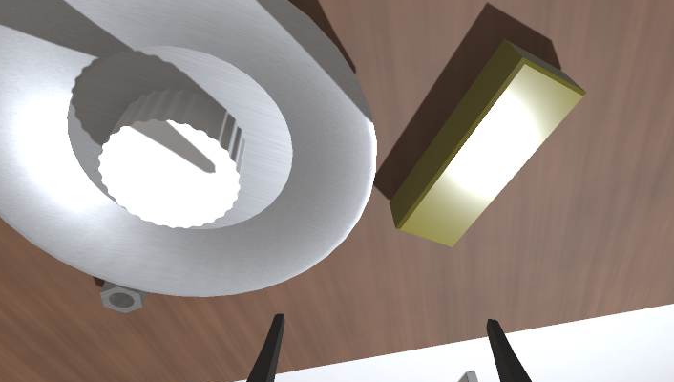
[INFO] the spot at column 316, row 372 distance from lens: 1739 mm
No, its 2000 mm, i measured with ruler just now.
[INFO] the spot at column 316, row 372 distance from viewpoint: 2000 mm
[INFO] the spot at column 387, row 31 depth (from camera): 195 mm
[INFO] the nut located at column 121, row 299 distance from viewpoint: 284 mm
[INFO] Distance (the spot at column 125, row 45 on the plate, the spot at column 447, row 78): 141 mm
